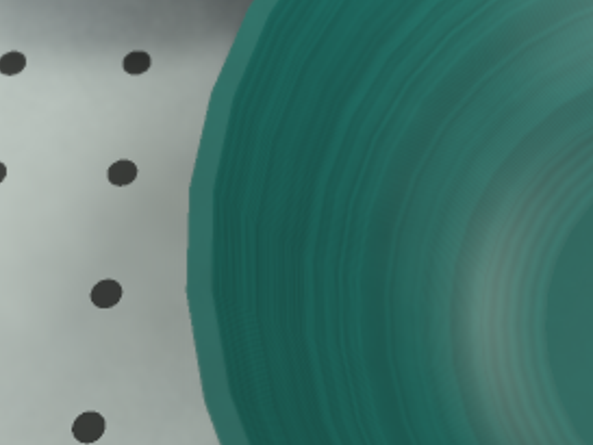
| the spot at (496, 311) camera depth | 193 millimeters |
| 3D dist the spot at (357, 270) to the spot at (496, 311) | 26 millimeters |
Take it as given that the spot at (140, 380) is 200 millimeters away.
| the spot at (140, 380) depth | 200 millimeters |
